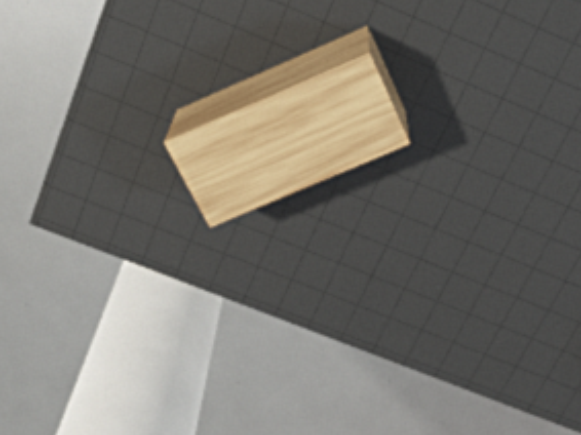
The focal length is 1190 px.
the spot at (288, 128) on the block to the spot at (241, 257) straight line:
7.7 centimeters
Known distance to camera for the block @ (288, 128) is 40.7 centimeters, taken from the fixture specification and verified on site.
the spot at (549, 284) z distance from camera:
46.5 centimeters
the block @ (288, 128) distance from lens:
40.7 centimeters
